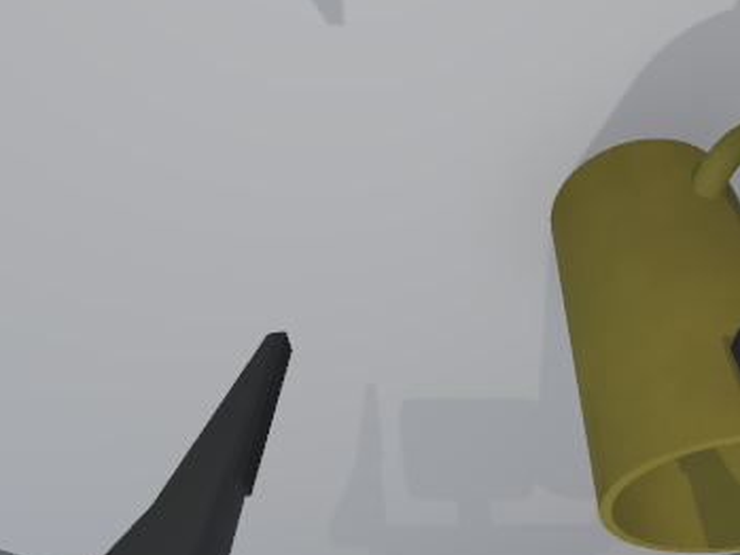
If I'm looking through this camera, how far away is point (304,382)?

Approx. 313 mm.

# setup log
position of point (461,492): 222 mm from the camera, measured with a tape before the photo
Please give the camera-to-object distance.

222 mm.

